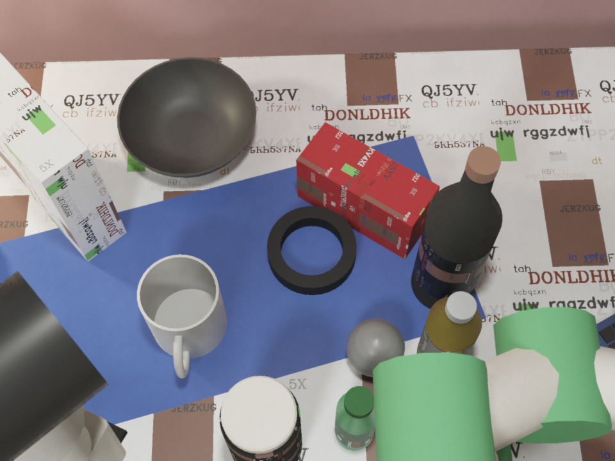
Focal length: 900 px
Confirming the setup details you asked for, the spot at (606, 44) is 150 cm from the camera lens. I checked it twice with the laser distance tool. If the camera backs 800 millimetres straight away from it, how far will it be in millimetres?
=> 2300 millimetres
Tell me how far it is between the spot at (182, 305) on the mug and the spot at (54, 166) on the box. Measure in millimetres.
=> 247 millimetres
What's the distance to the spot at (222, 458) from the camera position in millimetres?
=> 1017 millimetres
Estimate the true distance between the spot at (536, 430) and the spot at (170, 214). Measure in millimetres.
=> 580 millimetres
